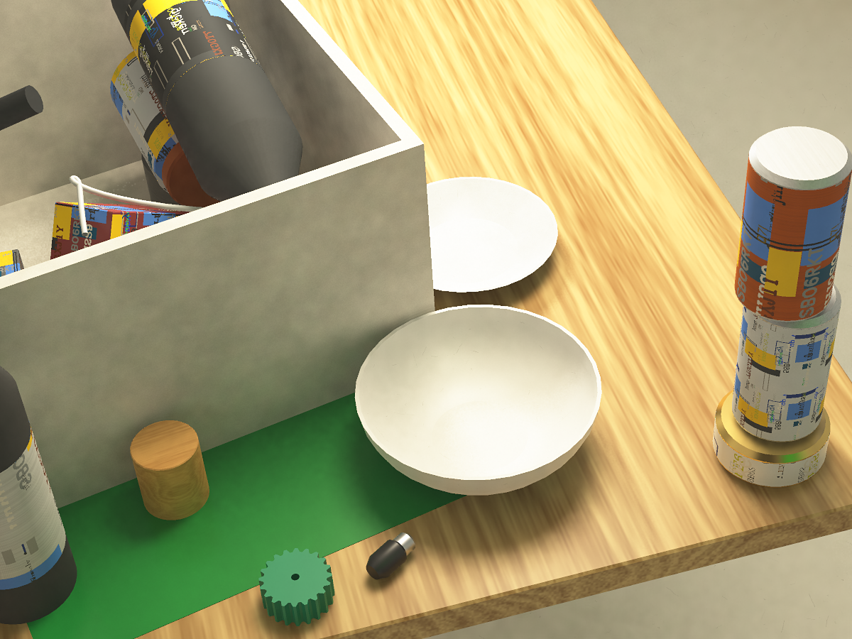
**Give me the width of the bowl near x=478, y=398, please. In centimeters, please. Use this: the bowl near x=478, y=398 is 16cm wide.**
16

